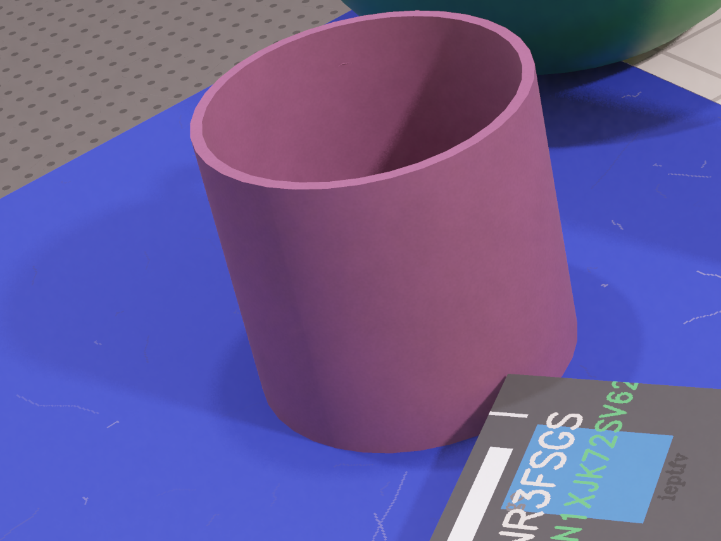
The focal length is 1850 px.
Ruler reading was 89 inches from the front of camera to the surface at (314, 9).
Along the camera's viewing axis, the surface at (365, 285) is 15.5 inches out.
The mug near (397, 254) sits 15.3 inches from the camera.
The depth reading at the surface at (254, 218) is 15.6 inches.
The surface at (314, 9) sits 89 inches from the camera.
